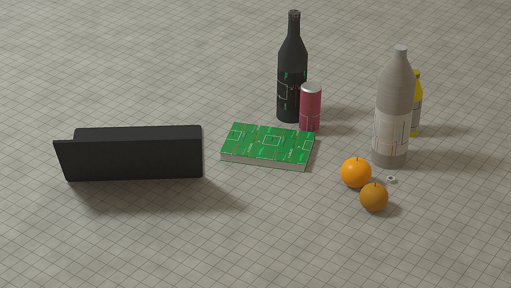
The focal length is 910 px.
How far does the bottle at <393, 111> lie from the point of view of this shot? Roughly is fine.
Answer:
around 212 cm
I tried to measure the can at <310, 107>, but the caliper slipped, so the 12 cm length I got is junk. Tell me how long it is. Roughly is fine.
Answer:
around 13 cm
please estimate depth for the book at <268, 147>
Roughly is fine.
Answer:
around 225 cm
